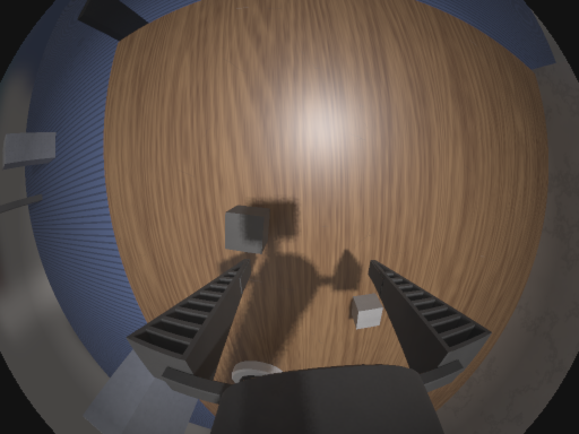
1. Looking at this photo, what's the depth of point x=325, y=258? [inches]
About 8 in.
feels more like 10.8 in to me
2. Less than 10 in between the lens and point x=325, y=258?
Yes.
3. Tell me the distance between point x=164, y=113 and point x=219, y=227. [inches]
About 5.9 in.
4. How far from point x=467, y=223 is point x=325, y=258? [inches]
About 7.7 in.
